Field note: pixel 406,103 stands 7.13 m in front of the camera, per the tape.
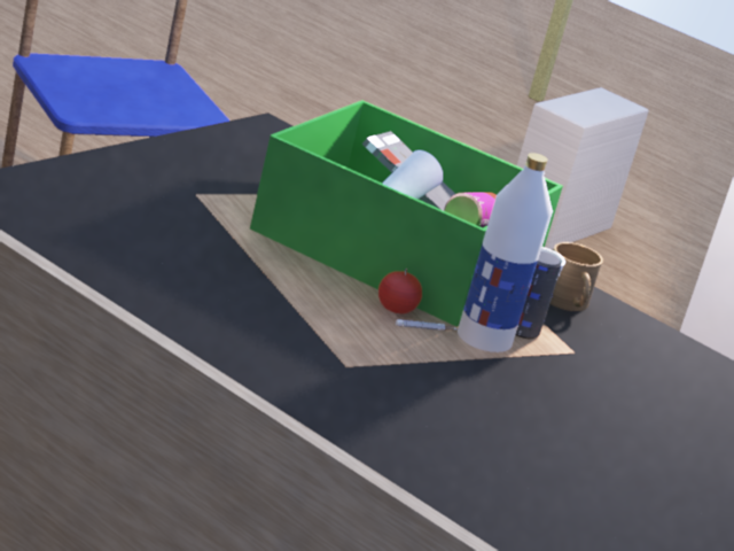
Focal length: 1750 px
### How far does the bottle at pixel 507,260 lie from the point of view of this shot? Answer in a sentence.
It's 3.16 m away.

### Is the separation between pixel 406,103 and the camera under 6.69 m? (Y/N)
N

